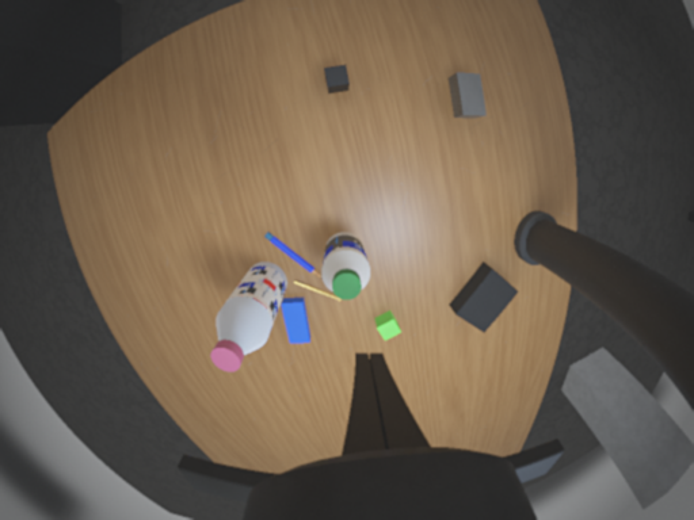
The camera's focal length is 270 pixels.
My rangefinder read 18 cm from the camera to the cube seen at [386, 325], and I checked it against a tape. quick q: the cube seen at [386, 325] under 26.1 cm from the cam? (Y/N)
Y
